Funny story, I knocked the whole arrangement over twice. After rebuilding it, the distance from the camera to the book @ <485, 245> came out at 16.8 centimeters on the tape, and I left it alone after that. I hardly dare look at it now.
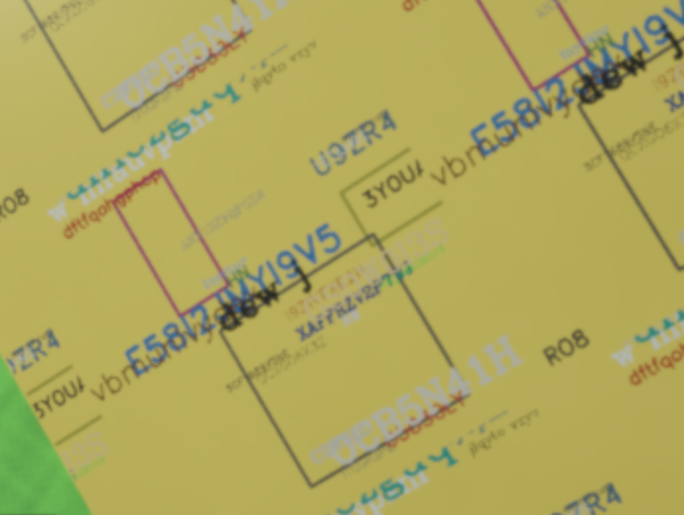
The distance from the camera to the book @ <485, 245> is 16.8 centimeters.
